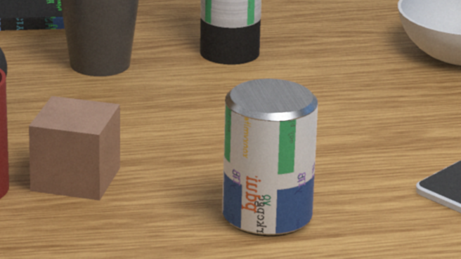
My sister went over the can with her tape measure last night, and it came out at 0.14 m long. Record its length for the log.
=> 0.14 m.
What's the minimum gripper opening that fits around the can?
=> 0.08 m.
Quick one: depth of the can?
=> 1.49 m.
